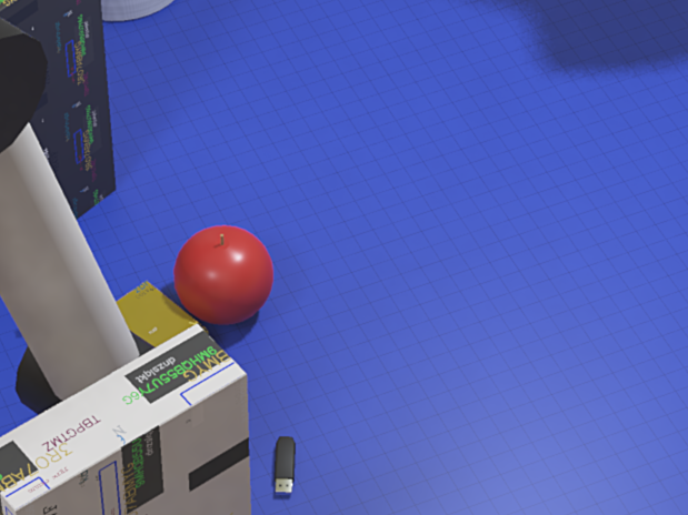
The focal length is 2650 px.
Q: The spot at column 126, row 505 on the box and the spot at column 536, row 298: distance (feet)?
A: 1.8 feet.
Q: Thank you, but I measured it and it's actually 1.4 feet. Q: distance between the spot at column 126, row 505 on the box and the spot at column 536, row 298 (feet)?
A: 1.4 feet.
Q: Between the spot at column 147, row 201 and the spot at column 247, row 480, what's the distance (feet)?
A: 1.2 feet.
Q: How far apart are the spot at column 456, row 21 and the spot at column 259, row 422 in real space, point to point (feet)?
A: 1.3 feet.
